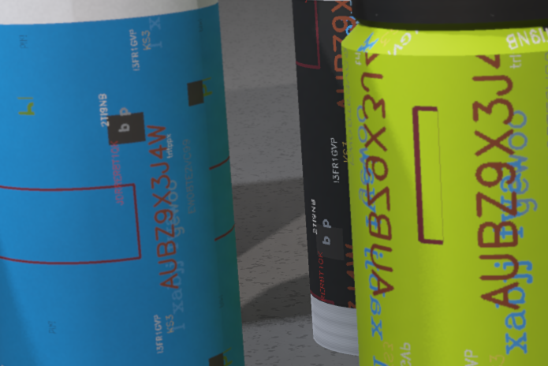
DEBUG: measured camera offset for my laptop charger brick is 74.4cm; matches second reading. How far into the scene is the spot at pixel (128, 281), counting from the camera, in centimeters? 39cm
